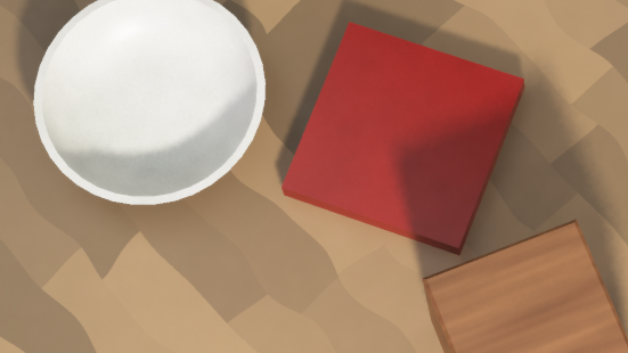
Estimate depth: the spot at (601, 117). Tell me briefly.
The camera sees the spot at (601, 117) at a depth of 94 cm.

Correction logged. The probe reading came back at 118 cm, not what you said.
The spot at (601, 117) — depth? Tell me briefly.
In camera coordinates, the spot at (601, 117) has a depth of 118 cm.

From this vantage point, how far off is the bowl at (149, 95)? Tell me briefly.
The distance between the lens and the bowl at (149, 95) is 120 cm.

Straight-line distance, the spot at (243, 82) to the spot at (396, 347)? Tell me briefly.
The straight-line distance between the spot at (243, 82) and the spot at (396, 347) is 14 cm.

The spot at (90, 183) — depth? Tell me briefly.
The spot at (90, 183) has a depth from the camera of 117 cm.

